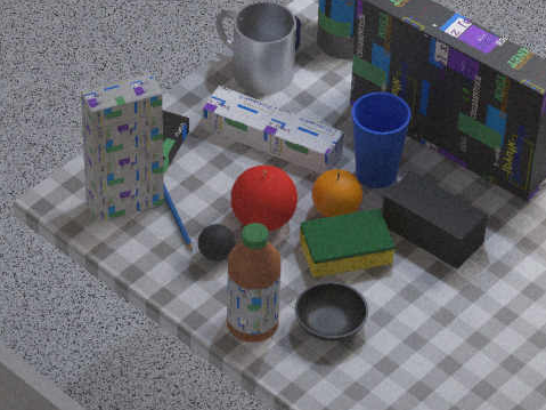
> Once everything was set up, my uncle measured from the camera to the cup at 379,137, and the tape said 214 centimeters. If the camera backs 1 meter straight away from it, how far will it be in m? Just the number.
3.14
